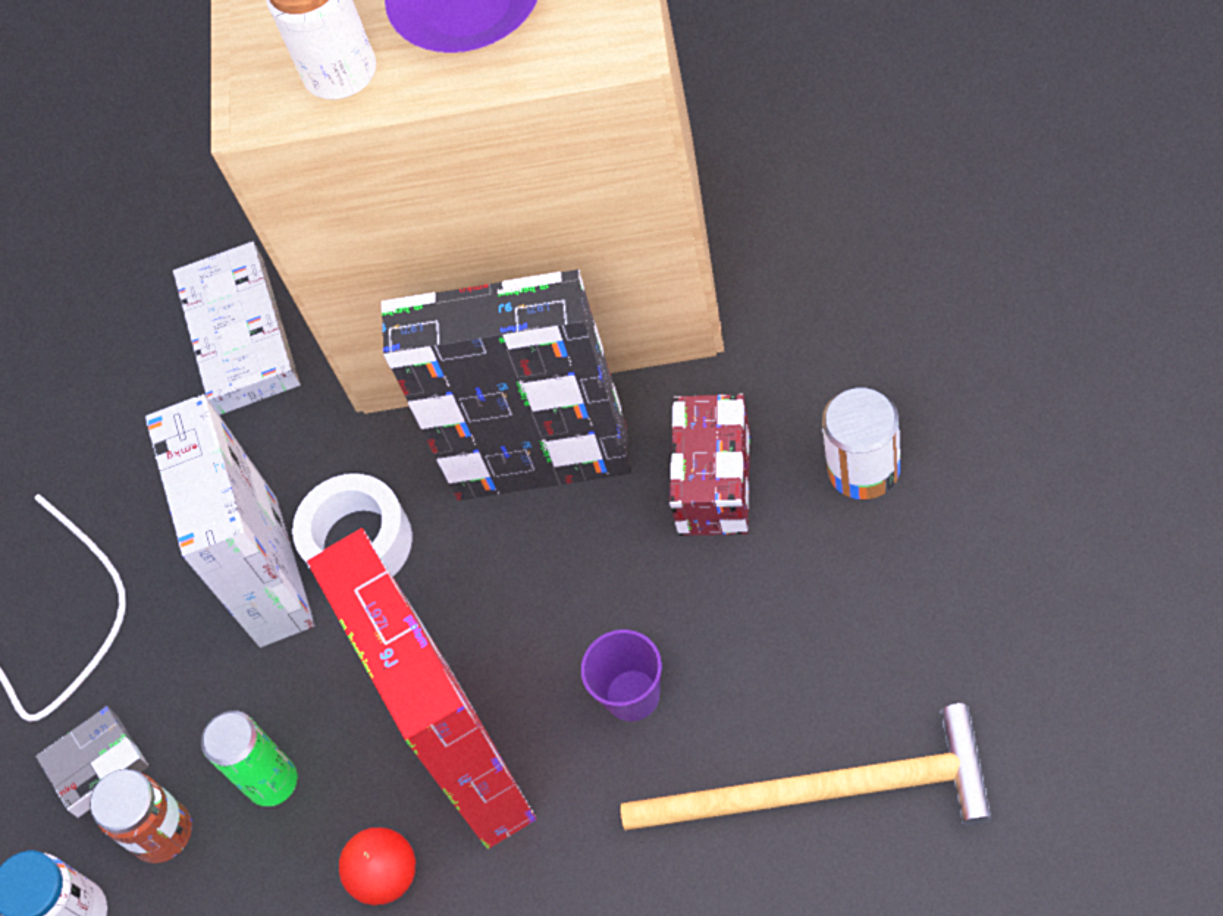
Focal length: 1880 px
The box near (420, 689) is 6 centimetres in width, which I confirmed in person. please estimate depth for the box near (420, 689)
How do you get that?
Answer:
Physical size = 6.0 cm (from the question)
Endpoints: (389, 709), (451, 673)
Apparent size = √((451 − 389)² + (709 − 673)²) = 72 px
Distance from the camera = focal length × physical size / apparent size = 1880 × 6.0 / 72 = 156.7 cm
